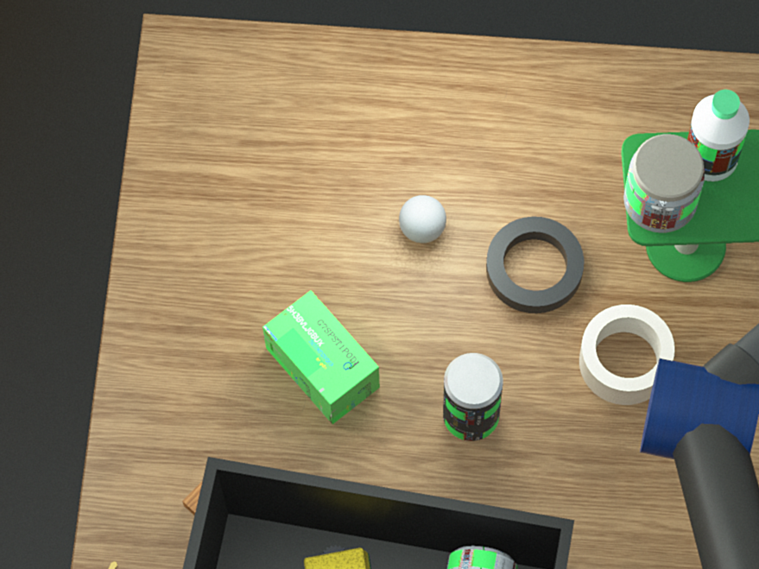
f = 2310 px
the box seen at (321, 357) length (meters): 0.14
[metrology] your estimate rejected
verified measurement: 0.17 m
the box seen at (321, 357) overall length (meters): 0.17
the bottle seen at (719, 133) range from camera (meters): 3.11
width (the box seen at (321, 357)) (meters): 0.11
